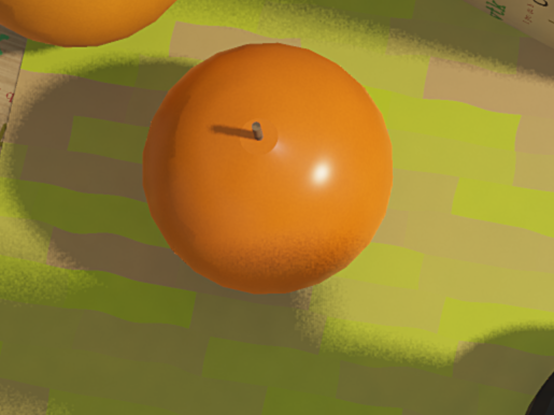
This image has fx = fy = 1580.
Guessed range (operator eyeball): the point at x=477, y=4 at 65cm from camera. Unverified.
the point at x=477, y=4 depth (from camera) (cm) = 51
